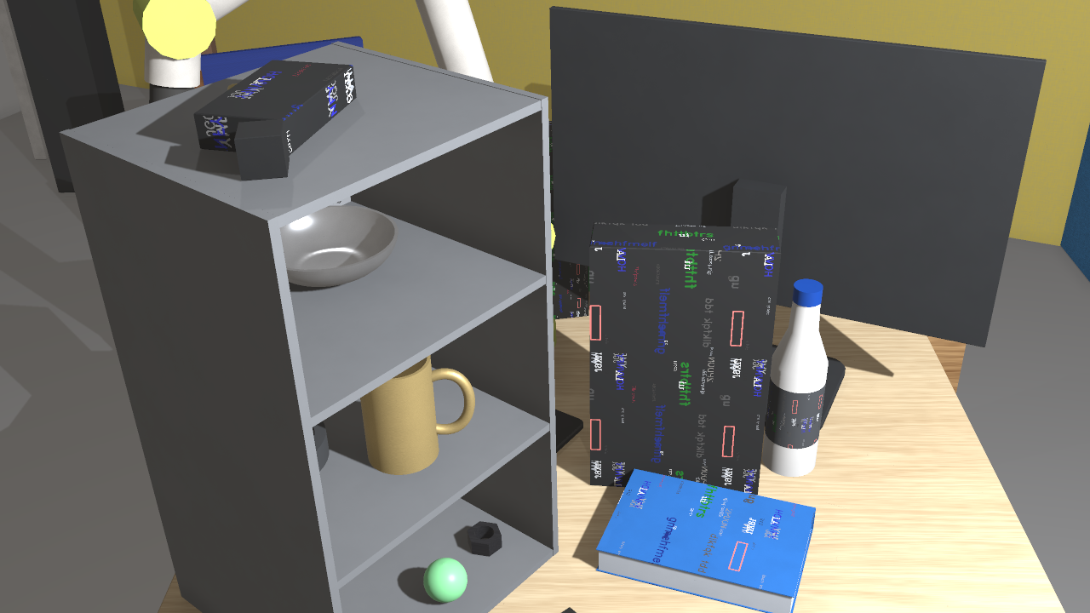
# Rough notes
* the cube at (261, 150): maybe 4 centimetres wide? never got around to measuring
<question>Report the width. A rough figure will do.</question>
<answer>3 centimetres</answer>
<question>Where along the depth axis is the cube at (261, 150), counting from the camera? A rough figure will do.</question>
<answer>76 centimetres</answer>
